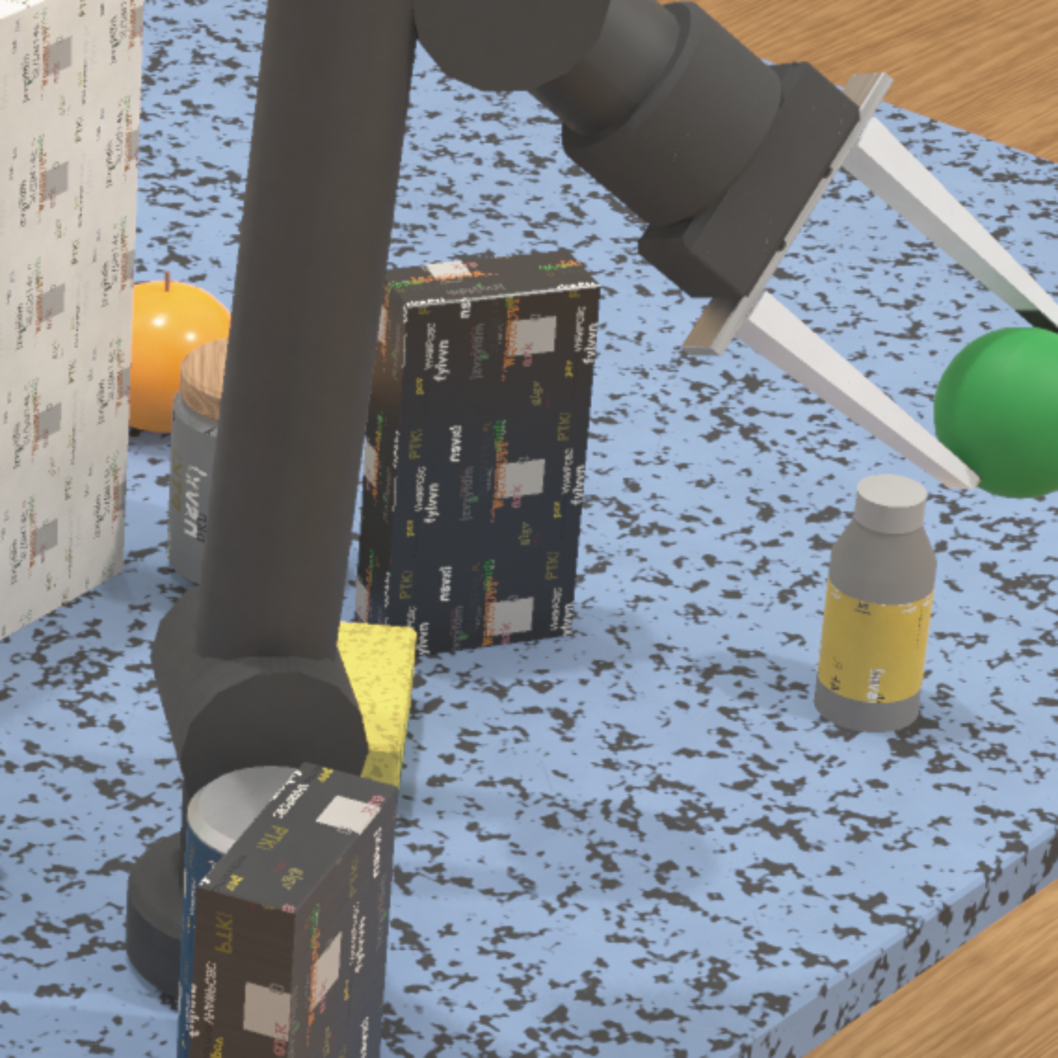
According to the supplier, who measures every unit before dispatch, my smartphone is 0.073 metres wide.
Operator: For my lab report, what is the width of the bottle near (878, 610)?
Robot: 0.04 metres
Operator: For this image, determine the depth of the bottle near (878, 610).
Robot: 2.07 metres
